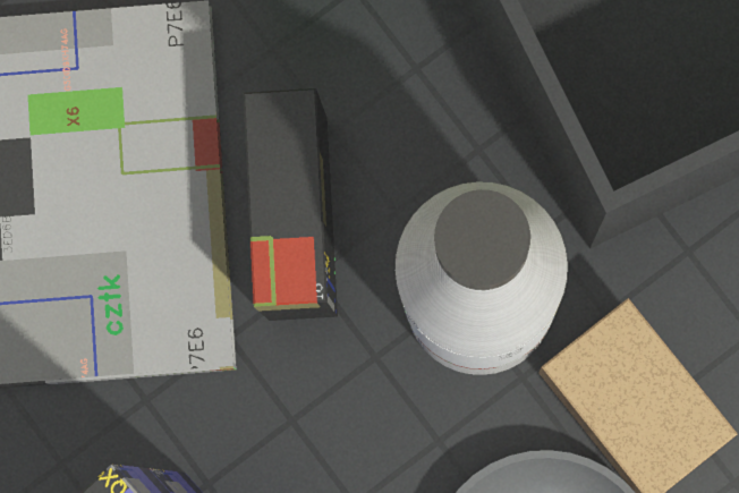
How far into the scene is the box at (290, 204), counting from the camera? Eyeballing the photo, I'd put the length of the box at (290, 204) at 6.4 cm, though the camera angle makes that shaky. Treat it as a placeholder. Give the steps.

Physical size ≈ 9.2 cm
Edges: (283, 91), (296, 318)
Size in the image = √((296 - 283)² + (318 - 91)²) = 227 px
Focal length ≈ 2390 px
Distance from the camera = focal length · physical size / size in the image = 2390 · 9.2 / 227 = 96.9 cm
